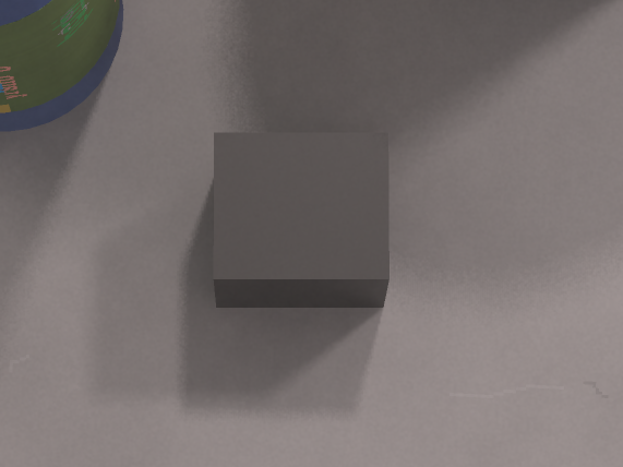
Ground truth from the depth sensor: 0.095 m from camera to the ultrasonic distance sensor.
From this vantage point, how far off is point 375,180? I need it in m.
0.548 m
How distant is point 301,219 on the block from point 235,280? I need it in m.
0.015 m
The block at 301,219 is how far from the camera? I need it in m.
0.547 m
